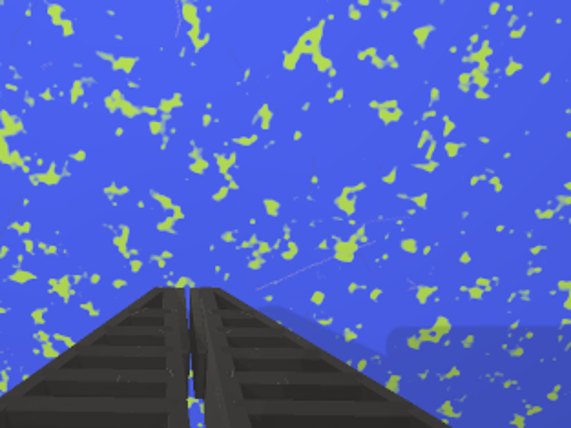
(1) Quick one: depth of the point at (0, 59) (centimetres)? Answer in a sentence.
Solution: The camera depth at the point at (0, 59) is 11 cm.
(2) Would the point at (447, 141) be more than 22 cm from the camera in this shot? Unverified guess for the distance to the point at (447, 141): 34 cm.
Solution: No
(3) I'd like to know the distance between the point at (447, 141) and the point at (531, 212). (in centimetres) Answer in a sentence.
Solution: Measured in 3D, the distance from the point at (447, 141) to the point at (531, 212) is 3 cm.
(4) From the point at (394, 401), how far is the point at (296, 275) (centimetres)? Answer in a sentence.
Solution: The straight-line distance between the point at (394, 401) and the point at (296, 275) is 7 cm.
